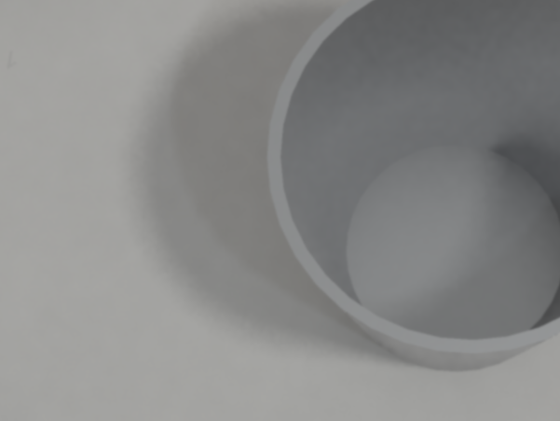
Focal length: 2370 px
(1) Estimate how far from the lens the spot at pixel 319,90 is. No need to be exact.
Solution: 55 cm.
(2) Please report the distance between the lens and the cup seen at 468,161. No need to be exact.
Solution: 63 cm.
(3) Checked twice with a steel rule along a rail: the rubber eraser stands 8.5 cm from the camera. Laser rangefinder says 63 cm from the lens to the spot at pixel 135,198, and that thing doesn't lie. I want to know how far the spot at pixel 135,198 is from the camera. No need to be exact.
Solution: 63 cm.
